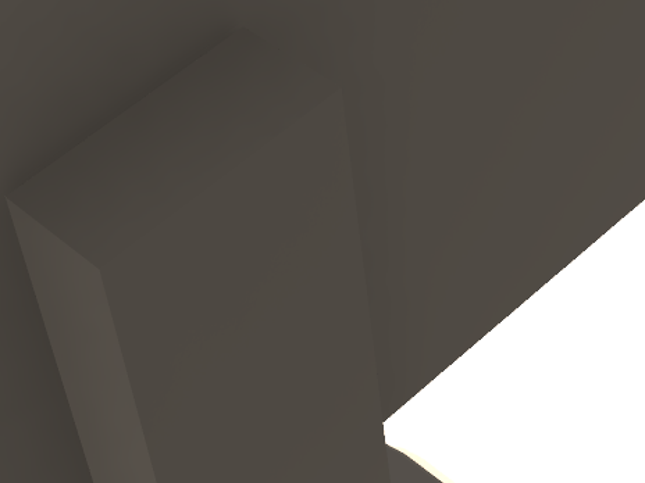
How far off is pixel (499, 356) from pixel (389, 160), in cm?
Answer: 25.3
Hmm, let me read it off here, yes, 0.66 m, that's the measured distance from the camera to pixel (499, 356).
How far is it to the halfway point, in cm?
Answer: 33
